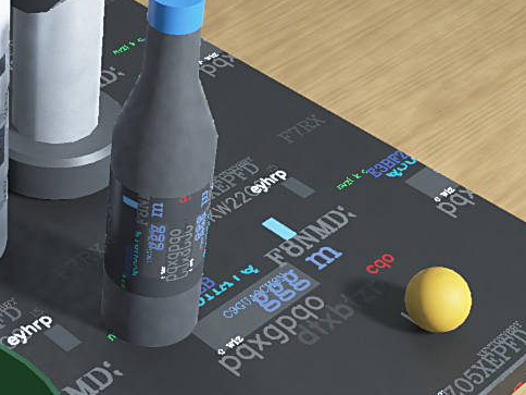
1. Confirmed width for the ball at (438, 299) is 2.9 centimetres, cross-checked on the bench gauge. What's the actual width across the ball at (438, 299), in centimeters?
2.9
